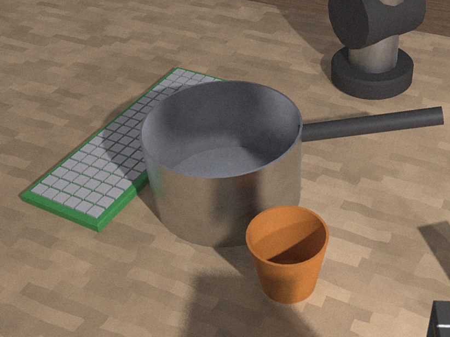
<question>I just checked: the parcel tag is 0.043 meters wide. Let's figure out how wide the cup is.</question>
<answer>0.082 meters.</answer>
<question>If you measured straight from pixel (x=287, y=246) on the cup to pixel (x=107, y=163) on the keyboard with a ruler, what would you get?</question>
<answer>0.3 meters.</answer>
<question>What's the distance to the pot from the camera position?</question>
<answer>0.907 meters.</answer>
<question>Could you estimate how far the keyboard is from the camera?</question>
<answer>0.868 meters.</answer>
